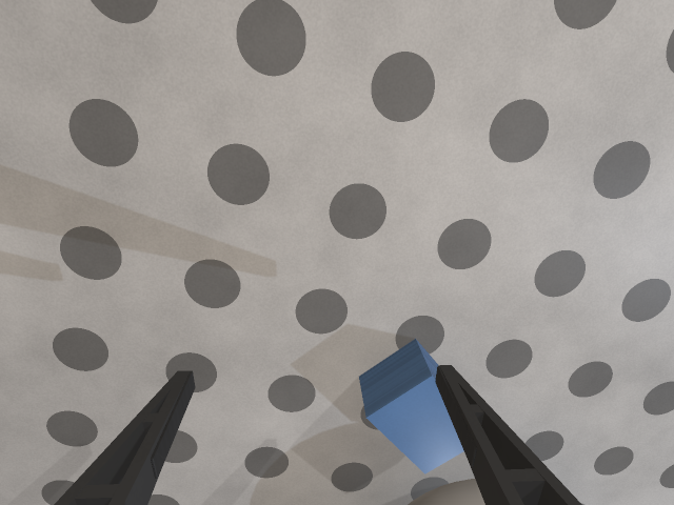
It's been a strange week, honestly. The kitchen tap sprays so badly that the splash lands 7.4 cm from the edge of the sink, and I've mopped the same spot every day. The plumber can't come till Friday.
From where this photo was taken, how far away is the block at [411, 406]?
approximately 13.8 cm
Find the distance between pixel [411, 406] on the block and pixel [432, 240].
approximately 6.1 cm
